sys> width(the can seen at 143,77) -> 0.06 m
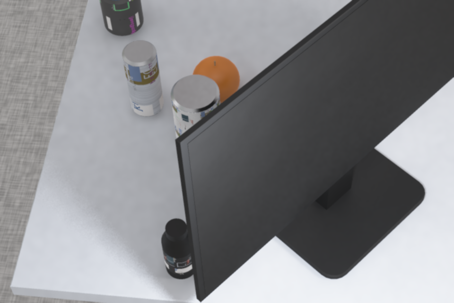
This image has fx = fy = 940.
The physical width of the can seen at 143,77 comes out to 0.06 m.
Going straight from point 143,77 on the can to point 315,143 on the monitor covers 0.42 m.
